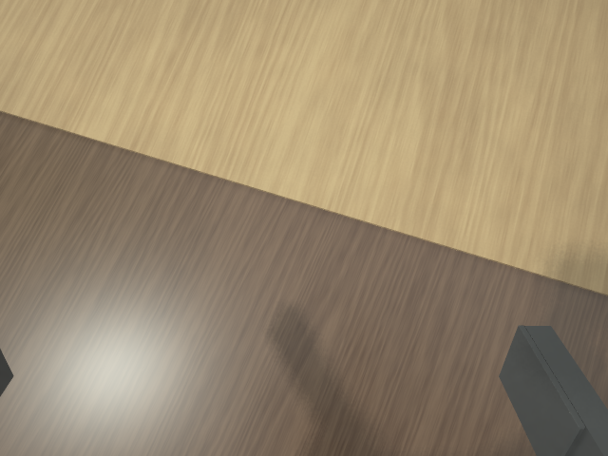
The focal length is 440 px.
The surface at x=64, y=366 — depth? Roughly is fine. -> 8 in
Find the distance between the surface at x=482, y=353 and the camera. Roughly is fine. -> 8 in
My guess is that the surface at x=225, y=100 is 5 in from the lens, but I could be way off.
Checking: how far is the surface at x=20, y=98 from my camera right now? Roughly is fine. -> 9 in
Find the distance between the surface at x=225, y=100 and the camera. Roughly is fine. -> 9 in
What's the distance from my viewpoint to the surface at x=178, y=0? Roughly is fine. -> 9 in
